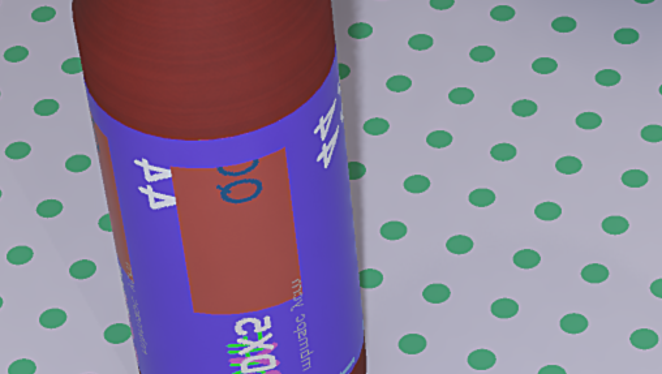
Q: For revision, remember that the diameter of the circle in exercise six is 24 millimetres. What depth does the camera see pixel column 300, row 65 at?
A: approximately 689 millimetres
